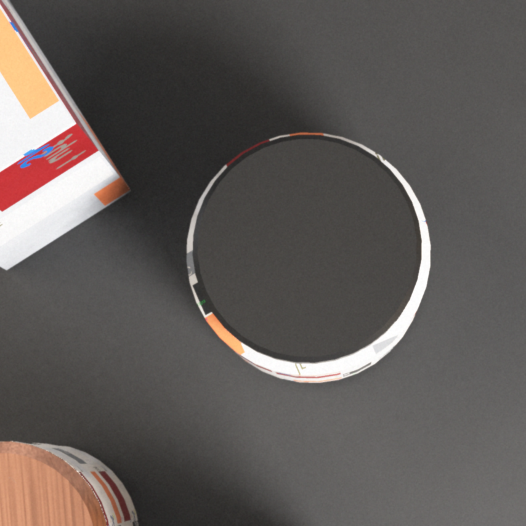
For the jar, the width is 88 mm.
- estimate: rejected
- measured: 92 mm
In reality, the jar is 92 mm wide.
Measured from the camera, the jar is 761 mm away.
